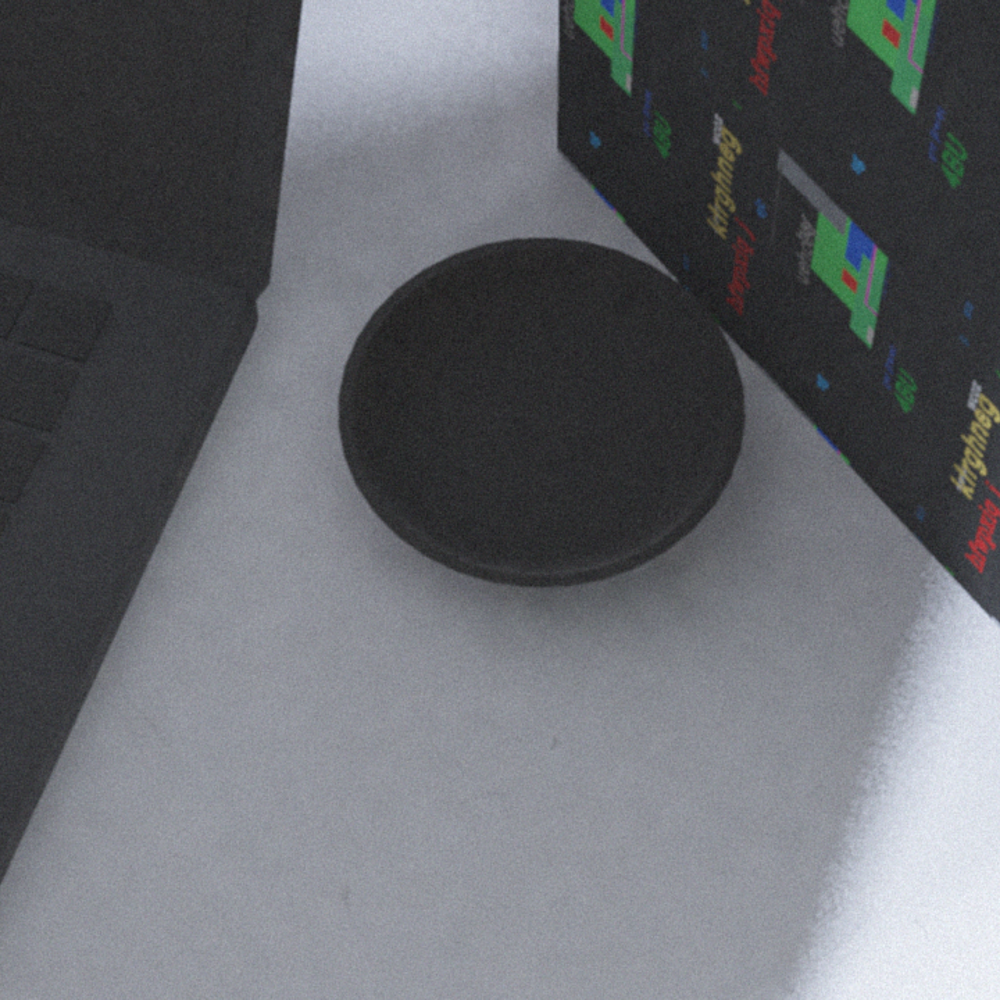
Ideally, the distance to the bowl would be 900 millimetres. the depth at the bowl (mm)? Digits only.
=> 669
